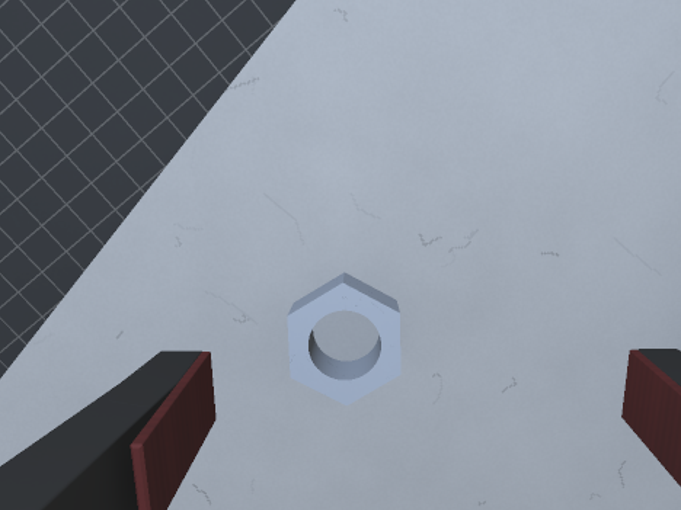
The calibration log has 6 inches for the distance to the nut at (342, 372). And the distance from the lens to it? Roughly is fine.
6 inches.
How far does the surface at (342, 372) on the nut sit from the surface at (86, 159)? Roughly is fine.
About 3 inches.
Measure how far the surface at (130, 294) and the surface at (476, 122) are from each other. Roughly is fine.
About 4 inches.
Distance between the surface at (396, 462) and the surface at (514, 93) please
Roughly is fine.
About 4 inches.
